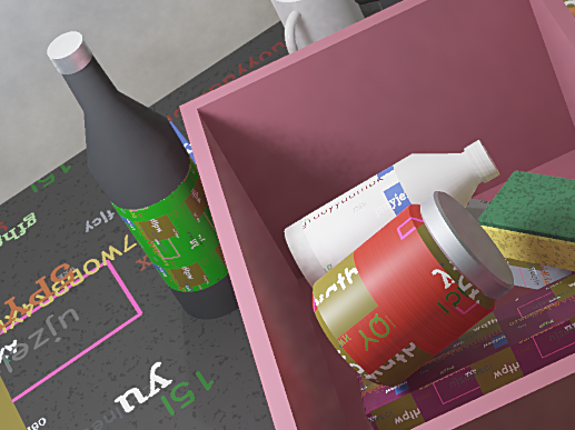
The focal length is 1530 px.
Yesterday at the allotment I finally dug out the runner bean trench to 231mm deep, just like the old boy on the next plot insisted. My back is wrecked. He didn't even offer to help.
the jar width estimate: 85mm
